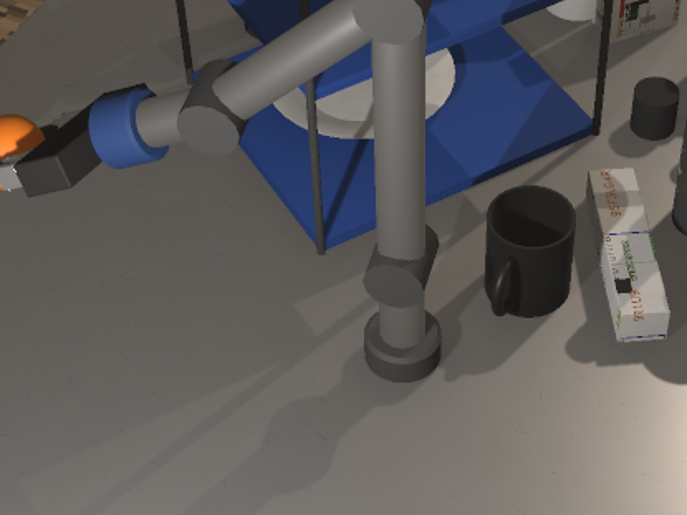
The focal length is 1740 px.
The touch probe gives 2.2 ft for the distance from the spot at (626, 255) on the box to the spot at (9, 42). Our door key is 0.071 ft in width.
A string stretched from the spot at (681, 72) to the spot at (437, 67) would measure 0.8 ft.
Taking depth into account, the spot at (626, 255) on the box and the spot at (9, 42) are 2.2 ft apart.
